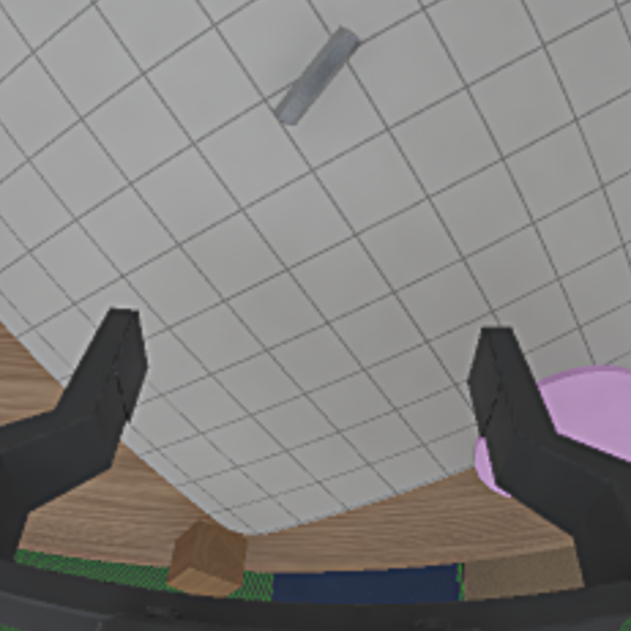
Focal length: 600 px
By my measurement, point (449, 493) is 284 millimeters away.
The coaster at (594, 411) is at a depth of 242 millimeters.
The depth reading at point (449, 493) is 284 millimeters.
